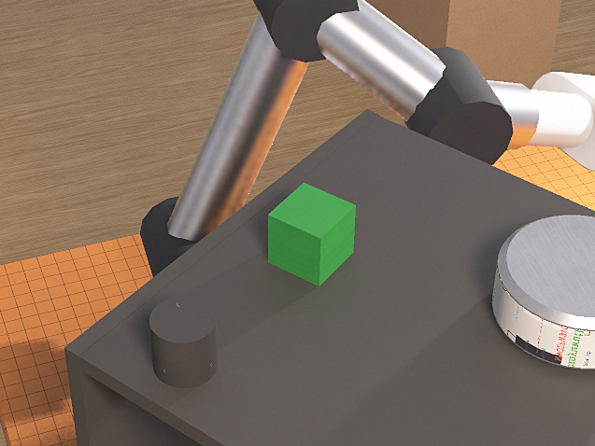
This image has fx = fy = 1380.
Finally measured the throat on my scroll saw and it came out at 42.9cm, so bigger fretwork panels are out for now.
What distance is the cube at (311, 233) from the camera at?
70.5cm
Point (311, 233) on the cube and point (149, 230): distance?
47.9cm
